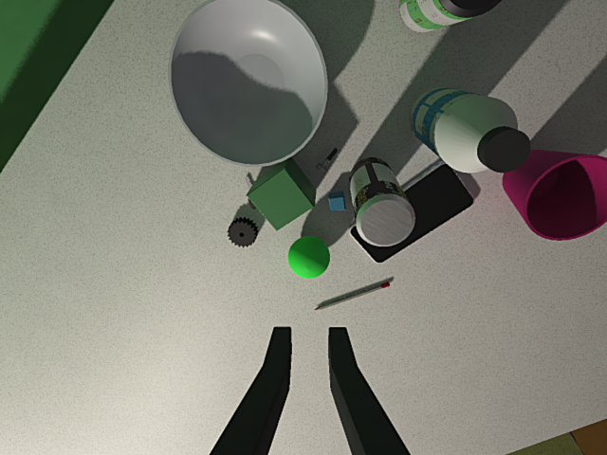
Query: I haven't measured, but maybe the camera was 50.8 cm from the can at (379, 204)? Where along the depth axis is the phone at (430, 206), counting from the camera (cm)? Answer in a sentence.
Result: The z-distance from the camera to the phone at (430, 206) is 42.1 cm.
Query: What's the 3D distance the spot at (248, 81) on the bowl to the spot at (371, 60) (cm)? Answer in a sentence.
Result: The straight-line distance between the spot at (248, 81) on the bowl and the spot at (371, 60) is 13.8 cm.
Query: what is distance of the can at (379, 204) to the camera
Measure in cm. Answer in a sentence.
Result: In camera coordinates, the can at (379, 204) has a depth of 29.1 cm.
